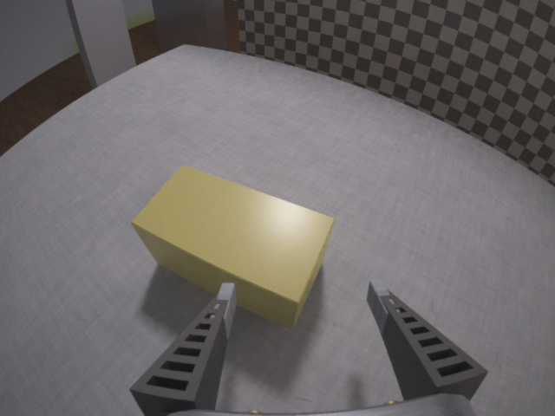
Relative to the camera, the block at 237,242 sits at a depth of 15 centimeters.
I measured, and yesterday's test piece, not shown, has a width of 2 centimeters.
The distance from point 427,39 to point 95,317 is 62 centimeters.
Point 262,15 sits 57 centimeters from the camera.
